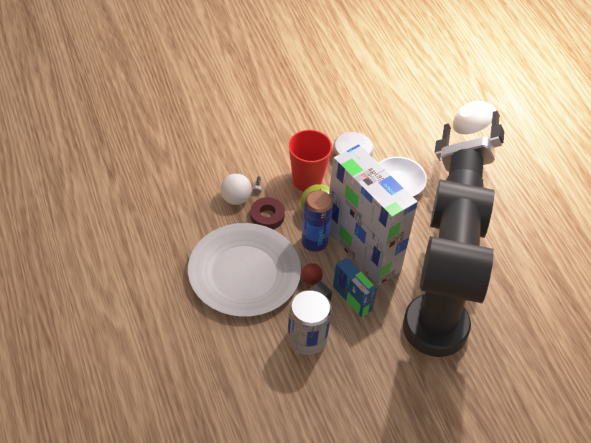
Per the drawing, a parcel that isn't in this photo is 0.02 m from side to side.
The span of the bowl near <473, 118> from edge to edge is 0.09 m.
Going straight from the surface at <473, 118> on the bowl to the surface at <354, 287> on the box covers 0.46 m.
